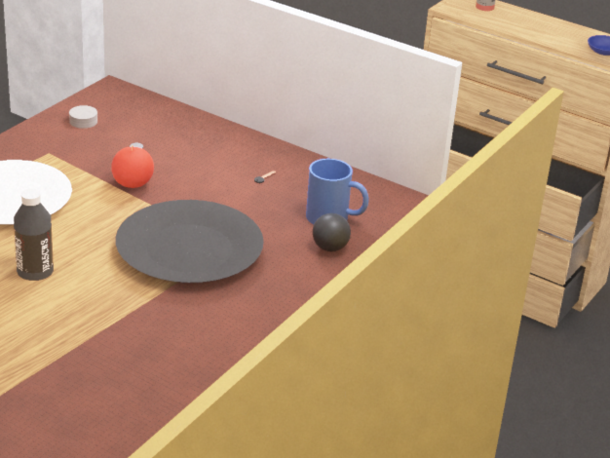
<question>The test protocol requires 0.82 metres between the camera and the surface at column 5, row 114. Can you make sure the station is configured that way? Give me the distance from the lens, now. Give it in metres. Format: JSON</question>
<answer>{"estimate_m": 4.49}</answer>
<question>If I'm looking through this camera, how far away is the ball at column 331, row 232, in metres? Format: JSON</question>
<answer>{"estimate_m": 2.2}</answer>
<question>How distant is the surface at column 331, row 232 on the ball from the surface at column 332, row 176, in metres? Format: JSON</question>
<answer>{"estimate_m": 0.16}</answer>
